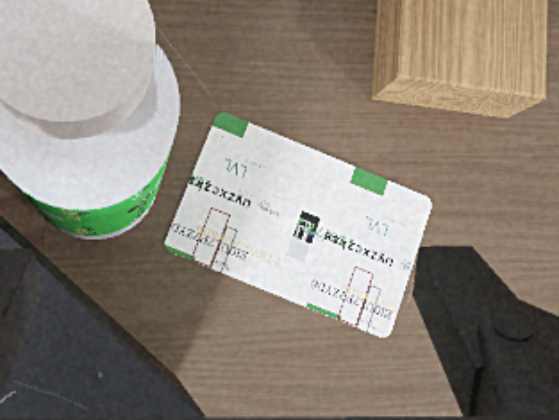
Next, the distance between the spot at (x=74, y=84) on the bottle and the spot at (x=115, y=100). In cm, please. 0.7 centimeters.
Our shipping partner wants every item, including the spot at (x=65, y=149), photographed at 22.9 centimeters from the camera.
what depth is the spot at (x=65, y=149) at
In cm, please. 13.5 centimeters.
